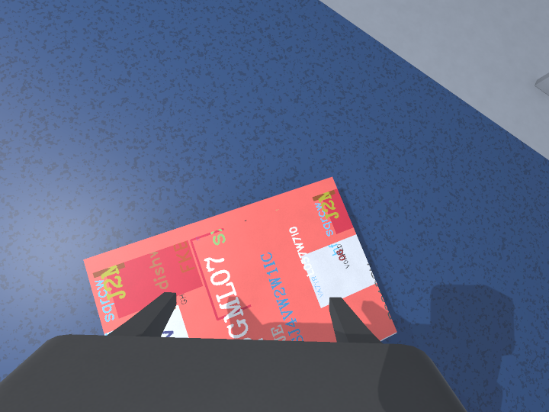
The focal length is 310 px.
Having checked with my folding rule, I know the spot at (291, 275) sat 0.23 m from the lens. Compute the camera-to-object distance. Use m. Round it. 0.23
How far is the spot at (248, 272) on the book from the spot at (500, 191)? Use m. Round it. 0.28
